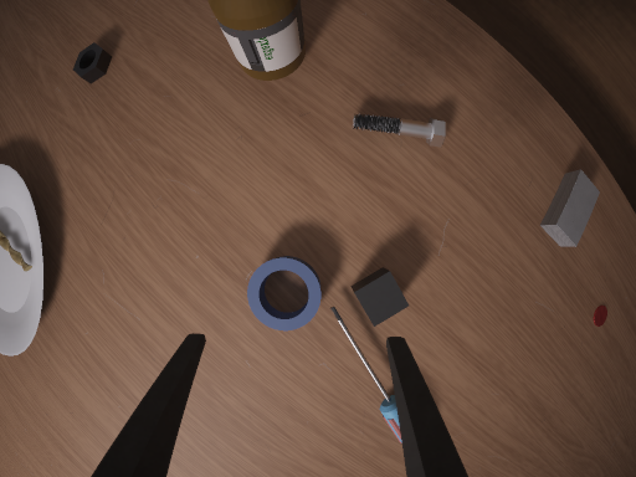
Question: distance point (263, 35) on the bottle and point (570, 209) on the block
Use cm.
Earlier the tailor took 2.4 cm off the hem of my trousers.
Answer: 24.6 cm

